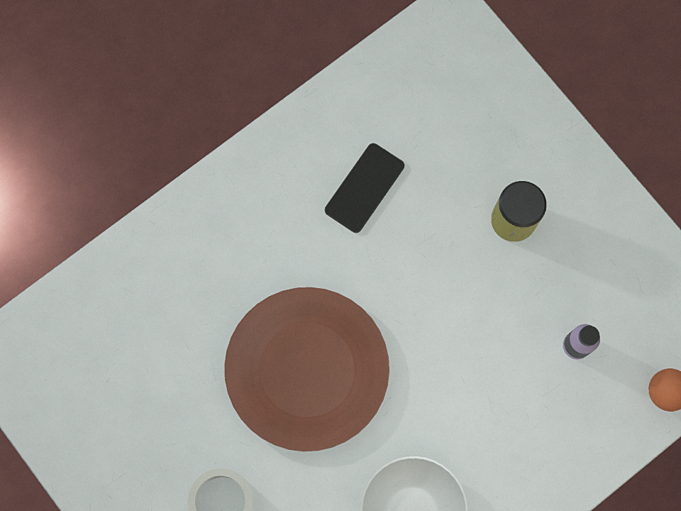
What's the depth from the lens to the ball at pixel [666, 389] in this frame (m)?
around 2.02 m
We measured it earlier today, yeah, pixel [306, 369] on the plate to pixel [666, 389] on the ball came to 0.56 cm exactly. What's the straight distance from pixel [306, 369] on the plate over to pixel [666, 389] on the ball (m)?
It looks closer to 0.56 m, so I'd double-check that 0.56 cm.
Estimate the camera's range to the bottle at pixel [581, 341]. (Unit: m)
around 1.99 m
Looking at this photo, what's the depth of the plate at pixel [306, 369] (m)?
around 2.08 m
